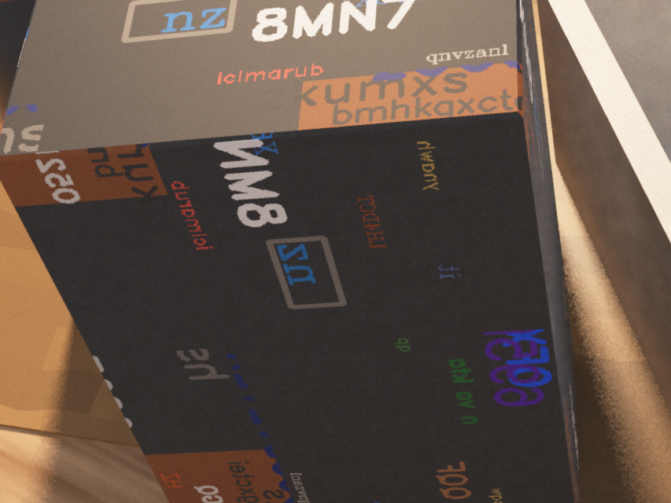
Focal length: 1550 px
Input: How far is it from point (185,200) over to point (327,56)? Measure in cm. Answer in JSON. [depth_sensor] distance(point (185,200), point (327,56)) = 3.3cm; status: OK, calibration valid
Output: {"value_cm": 3.3}
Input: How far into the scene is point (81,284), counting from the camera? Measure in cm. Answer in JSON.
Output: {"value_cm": 27.2}
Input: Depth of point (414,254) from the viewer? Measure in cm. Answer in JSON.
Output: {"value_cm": 26}
